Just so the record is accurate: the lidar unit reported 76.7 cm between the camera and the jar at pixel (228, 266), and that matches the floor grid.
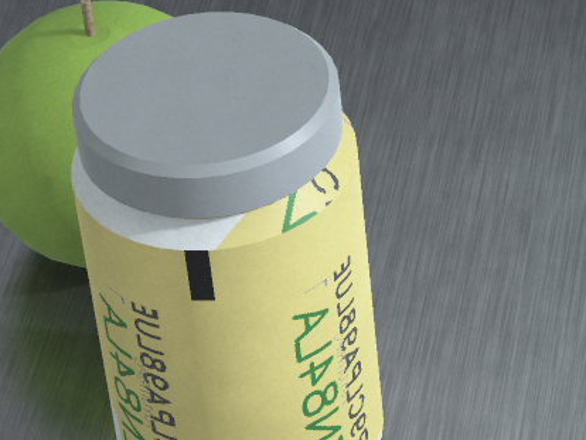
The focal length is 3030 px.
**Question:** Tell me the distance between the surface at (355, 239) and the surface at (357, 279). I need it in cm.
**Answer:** 1.2 cm.

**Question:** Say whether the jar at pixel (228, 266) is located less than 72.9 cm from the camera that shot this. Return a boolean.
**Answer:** False

